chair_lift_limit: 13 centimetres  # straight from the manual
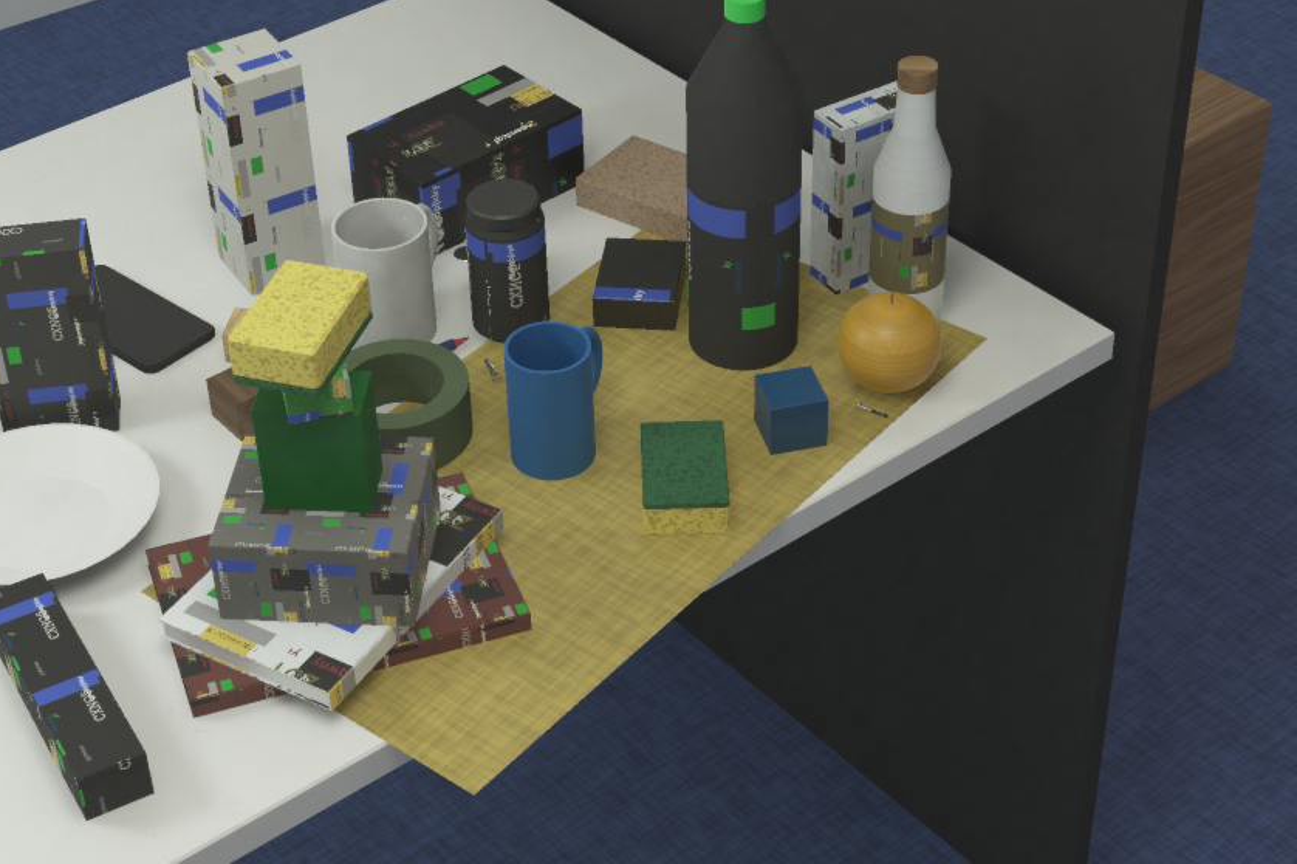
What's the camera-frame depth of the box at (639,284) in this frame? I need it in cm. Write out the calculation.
Real size ≈ 7.1 cm
Edges: (597, 281), (683, 286)
Size in pixels = √((683 - 597)² + (286 - 281)²) = 86 px
Focal length ≈ 2380 px
Distance = focal length × real size / size in pixels = 2380 × 7.1 / 86 = 196.5 cm
